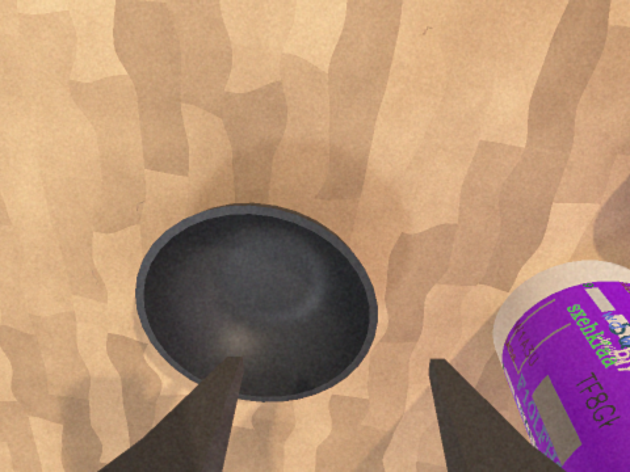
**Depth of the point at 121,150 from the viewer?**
About 177 mm.

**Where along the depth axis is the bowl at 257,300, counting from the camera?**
About 200 mm.

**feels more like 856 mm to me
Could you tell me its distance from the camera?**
About 200 mm.

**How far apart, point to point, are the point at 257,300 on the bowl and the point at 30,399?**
About 140 mm.

